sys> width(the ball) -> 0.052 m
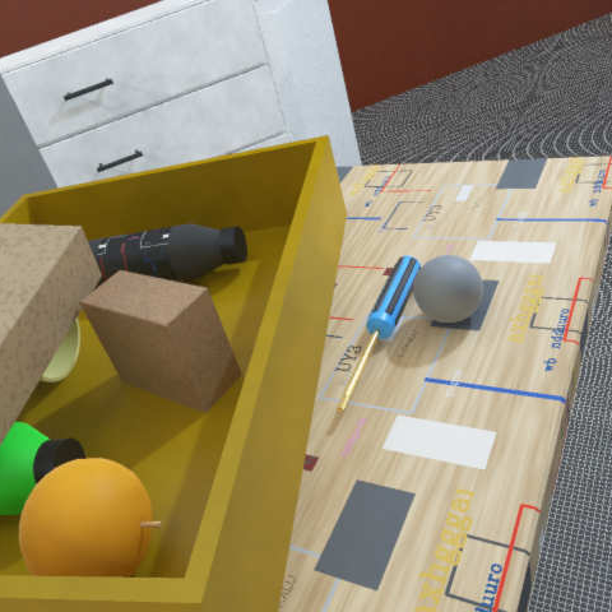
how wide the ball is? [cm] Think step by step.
Physical size ≈ 5.2 cm, as given
So the width is 5.2 cm.
